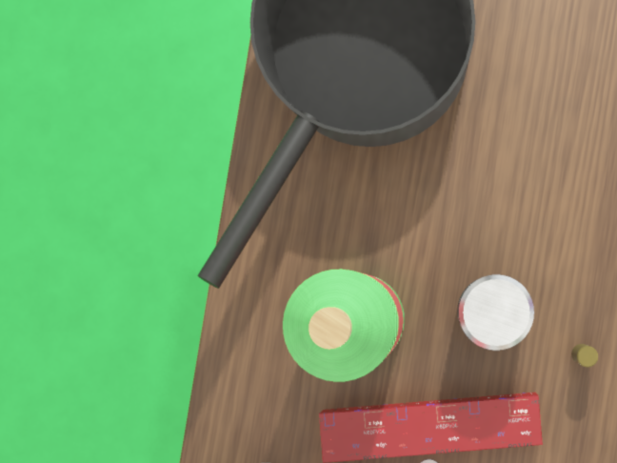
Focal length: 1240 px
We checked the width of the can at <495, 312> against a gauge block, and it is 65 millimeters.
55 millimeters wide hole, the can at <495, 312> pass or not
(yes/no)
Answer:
No.
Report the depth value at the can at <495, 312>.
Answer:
About 1070 millimeters.
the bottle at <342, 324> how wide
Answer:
About 90 millimeters.
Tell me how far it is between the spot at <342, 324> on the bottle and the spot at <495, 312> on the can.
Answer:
About 221 millimeters.
